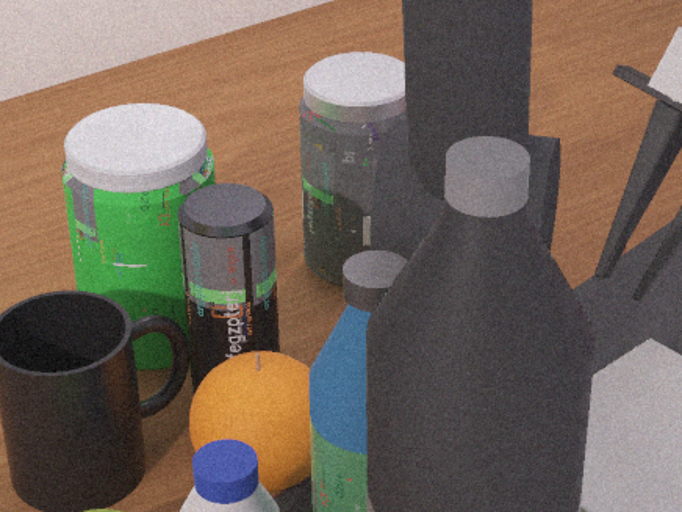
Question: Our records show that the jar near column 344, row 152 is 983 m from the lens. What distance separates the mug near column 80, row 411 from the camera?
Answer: 835 mm

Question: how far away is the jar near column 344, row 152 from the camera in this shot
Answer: It looks closer to 983 mm, so I'd double-check that 983 m.

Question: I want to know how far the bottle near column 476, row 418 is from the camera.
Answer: 584 mm

